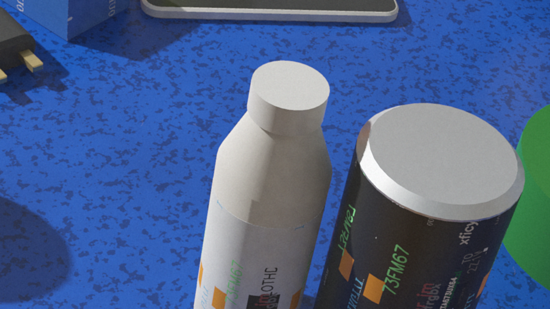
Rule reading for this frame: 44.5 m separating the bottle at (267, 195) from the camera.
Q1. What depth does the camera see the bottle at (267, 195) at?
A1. 44.5 m can't be right. It looks like about 44.5 cm.

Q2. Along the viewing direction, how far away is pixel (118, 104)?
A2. ~62.2 cm.

